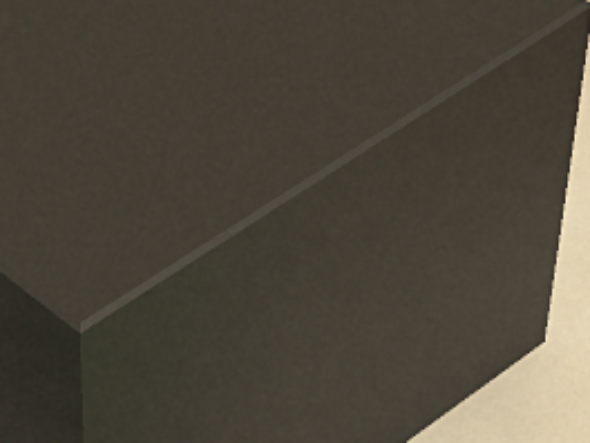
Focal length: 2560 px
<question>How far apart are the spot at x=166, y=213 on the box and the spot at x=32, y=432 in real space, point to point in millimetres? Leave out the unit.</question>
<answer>36</answer>
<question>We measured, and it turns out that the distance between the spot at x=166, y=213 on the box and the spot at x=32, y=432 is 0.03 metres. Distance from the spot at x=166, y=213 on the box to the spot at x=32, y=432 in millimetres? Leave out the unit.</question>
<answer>30</answer>
